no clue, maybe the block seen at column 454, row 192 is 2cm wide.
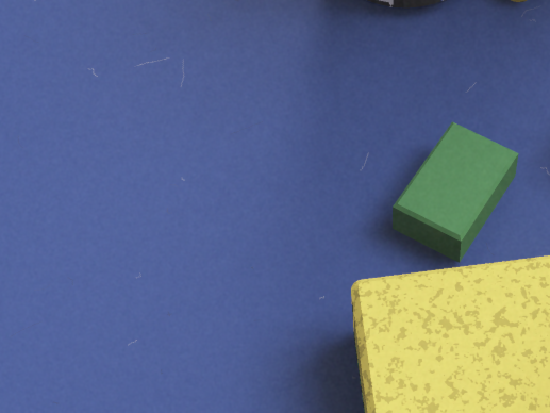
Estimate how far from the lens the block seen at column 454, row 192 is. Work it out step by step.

Real size ≈ 2.5 cm
Opposite edges: (420, 168), (489, 213)
Apparent size = √((489 − 420)² + (213 − 168)²) = 82 px
Focal length ≈ 1220 px
Distance = focal length × real size ÷ apparent size = 1220 × 2.5 ÷ 82 = 37.2 cm
